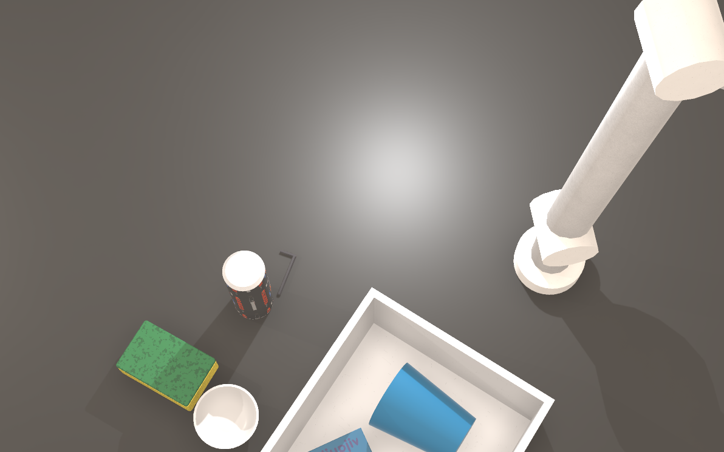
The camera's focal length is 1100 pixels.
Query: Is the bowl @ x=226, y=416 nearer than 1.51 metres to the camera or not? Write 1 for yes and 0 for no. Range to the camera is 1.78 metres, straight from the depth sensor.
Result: 0
